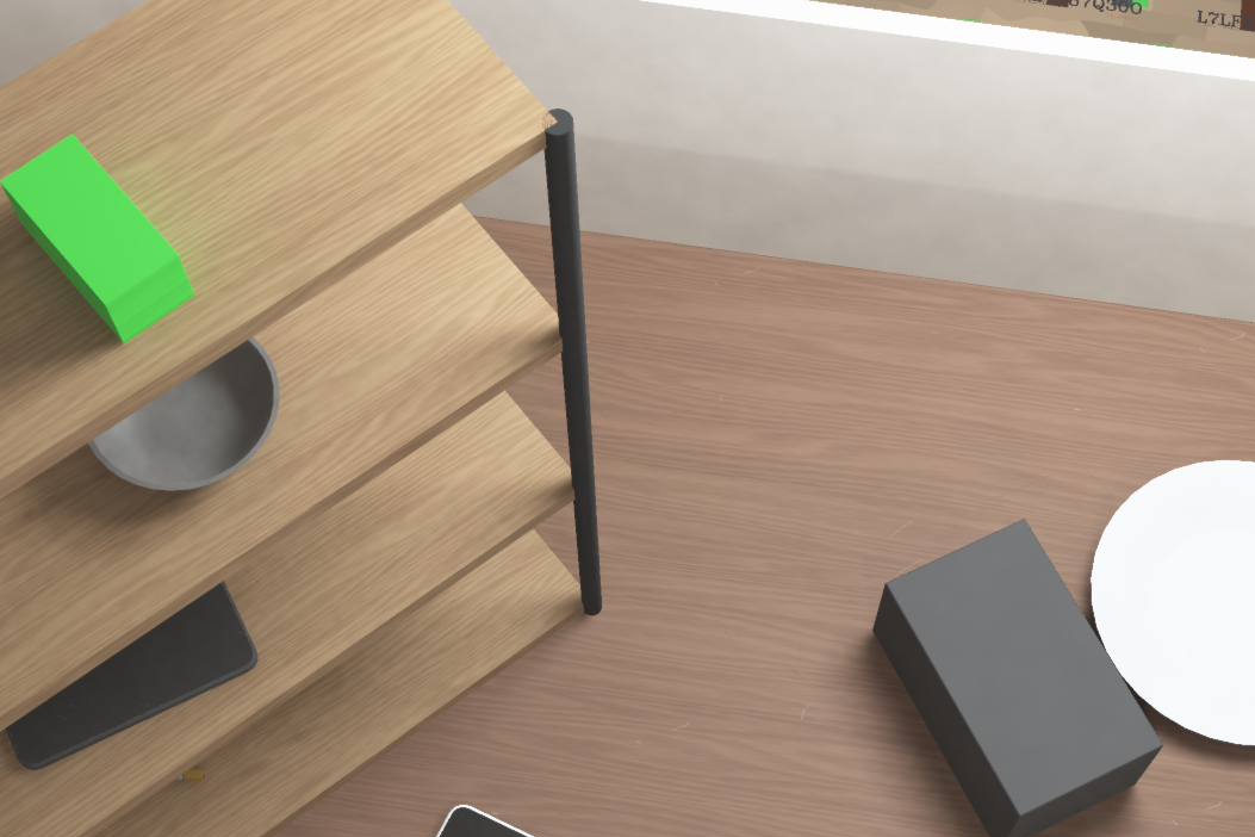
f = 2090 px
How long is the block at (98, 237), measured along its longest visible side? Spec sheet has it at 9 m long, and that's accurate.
Roughly 9 centimeters. The 9 m figure must have the wrong number or unit.
